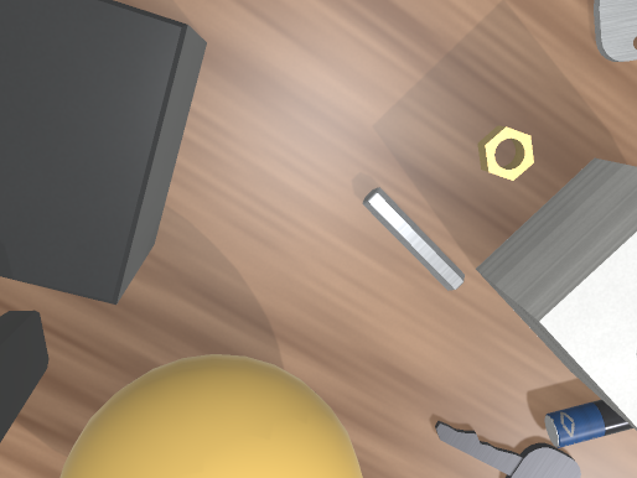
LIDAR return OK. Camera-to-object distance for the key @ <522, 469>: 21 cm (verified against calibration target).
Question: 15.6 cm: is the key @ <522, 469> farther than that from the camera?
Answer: yes

